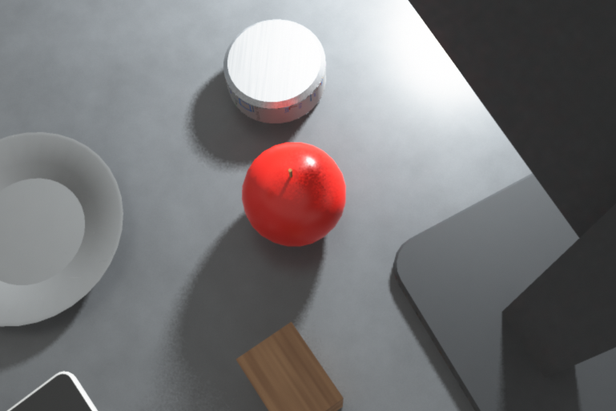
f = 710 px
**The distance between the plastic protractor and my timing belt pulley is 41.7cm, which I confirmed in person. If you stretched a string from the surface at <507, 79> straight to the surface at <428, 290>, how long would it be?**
18.8cm

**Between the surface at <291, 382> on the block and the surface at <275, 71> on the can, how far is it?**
25.6cm

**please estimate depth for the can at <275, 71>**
58cm

